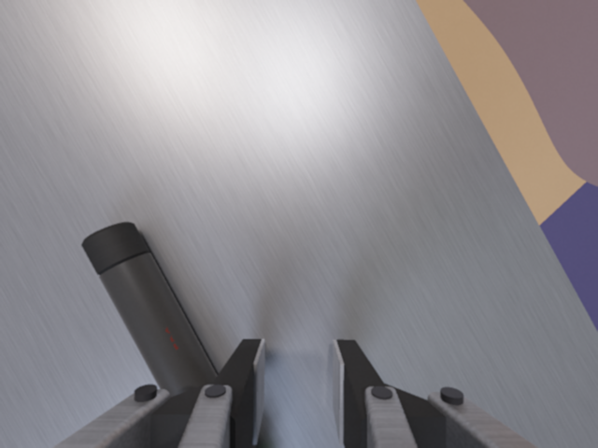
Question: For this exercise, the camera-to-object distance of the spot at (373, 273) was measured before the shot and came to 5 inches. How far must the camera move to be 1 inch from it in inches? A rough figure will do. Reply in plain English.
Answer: That comes to 4 inches.

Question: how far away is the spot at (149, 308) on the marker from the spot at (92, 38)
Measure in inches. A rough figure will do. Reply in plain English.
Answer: It comes to 4 inches.

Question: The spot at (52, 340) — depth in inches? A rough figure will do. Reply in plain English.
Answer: Depth: 5 inches.

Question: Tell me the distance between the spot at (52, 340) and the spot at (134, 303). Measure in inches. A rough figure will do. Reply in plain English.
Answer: 2 inches

